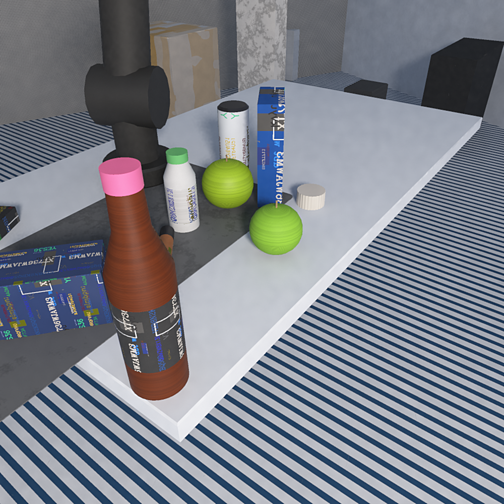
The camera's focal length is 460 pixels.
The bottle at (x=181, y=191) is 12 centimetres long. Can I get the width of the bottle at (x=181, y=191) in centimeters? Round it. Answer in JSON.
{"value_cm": 4}
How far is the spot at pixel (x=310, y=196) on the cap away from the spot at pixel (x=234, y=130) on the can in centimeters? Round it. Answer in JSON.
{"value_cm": 16}
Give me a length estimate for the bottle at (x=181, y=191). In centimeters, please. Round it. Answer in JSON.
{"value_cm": 12}
